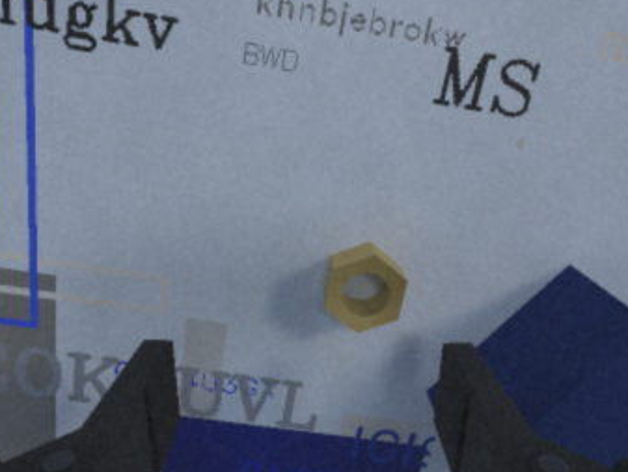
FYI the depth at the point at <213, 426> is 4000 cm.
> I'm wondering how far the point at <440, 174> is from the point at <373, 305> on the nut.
approx. 3.8 cm
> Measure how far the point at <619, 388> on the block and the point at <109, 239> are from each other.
approx. 12.6 cm
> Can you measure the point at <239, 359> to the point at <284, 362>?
approx. 1.3 cm
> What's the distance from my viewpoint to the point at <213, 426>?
4000 cm can't be right. It looks like about 14.9 cm.
